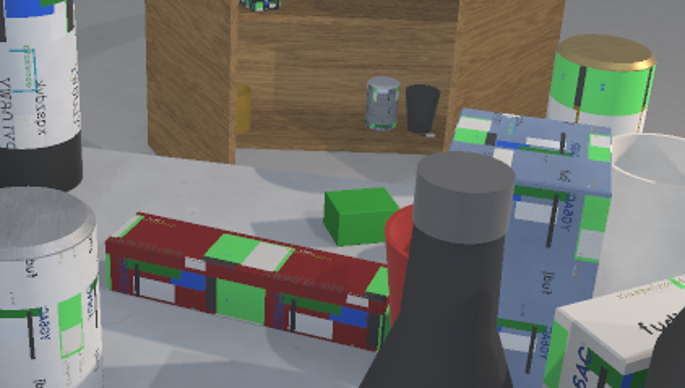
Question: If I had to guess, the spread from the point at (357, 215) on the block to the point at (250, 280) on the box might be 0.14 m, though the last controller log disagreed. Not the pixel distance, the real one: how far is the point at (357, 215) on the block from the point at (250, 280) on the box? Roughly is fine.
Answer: 0.12 m

